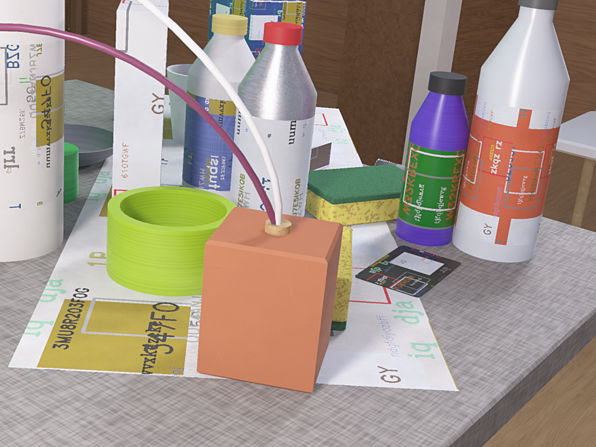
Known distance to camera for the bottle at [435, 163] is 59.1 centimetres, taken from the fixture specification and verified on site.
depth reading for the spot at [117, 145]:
55.5 centimetres.
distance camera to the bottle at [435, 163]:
59.1 centimetres.
